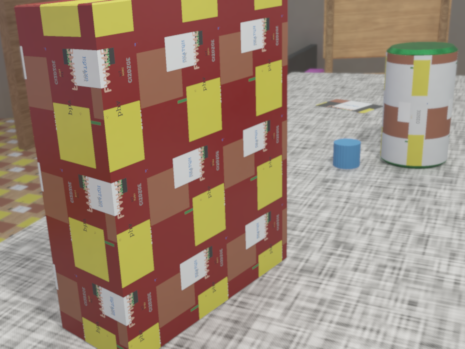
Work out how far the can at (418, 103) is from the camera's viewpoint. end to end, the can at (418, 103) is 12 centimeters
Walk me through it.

Real size: about 12.0 cm, as given
Opposite edges: (414, 169), (422, 41)
Size in pixels = sqrt((422 - 414)^2 + (169 - 41)^2) = 128 px
Focal length: about 570 px
Depth = focal length * real size / size in pixels = 570 * 12.0 / 128 = 53.4 cm
